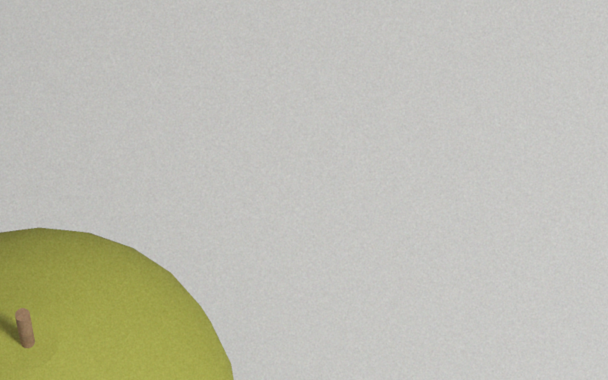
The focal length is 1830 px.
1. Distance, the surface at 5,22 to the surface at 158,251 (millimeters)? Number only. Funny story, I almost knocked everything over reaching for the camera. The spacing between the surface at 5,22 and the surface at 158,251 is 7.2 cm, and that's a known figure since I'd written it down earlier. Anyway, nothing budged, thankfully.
72
